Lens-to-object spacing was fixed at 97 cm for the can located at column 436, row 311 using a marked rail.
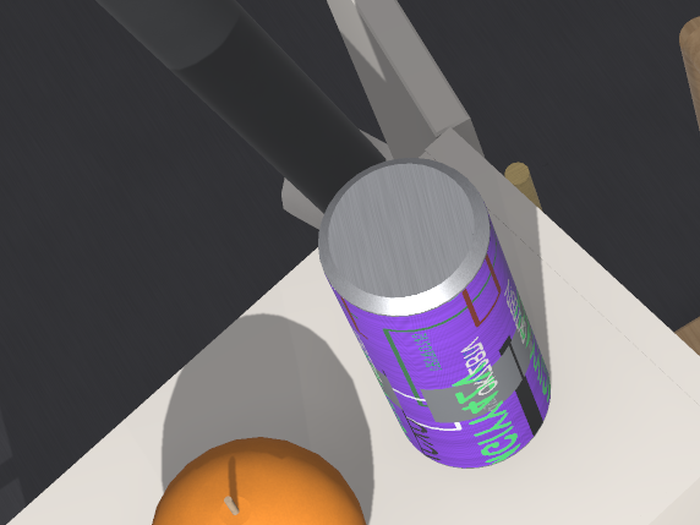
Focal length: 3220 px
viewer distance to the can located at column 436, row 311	97 cm.
